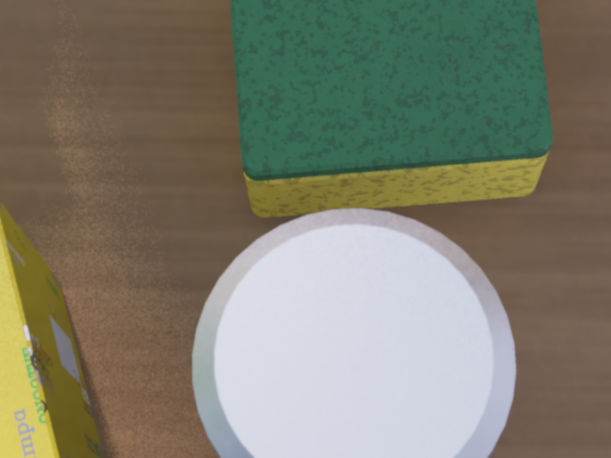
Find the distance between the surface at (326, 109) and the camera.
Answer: It's 361 mm away.
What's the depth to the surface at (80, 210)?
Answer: Roughly 394 mm from the viewpoint.
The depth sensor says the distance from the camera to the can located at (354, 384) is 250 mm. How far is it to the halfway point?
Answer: It works out to 125 mm.
